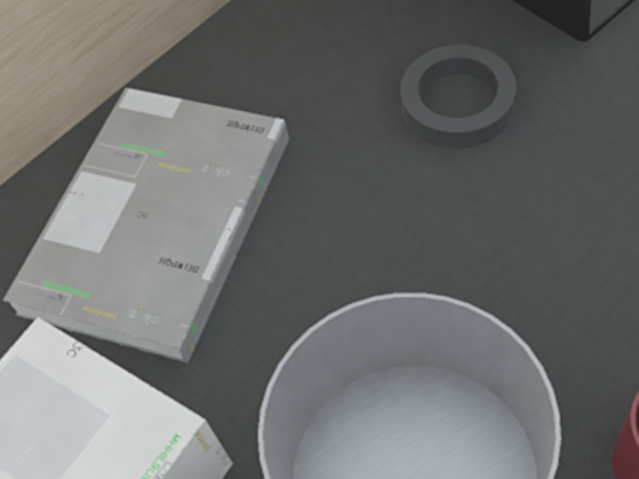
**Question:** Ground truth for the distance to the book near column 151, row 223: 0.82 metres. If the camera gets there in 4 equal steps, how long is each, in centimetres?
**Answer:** 20.5 cm

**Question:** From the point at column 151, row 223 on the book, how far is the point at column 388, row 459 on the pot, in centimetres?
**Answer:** Approx. 29.9 cm

